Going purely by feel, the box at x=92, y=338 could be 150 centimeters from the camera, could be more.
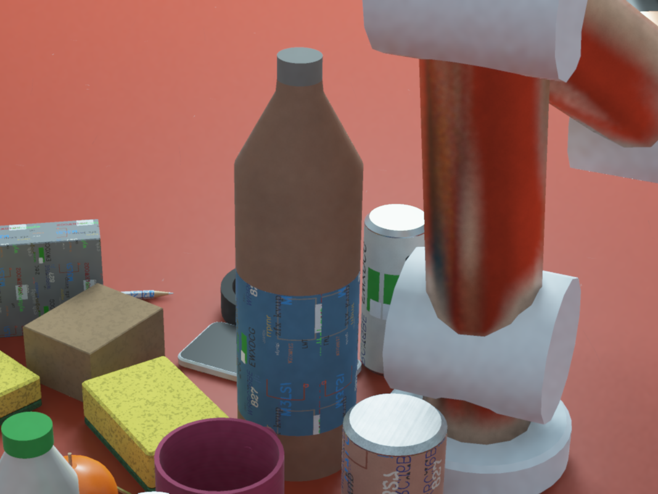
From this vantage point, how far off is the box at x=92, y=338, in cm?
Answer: 114 centimeters.
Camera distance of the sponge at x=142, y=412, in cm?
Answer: 107.2 centimeters.
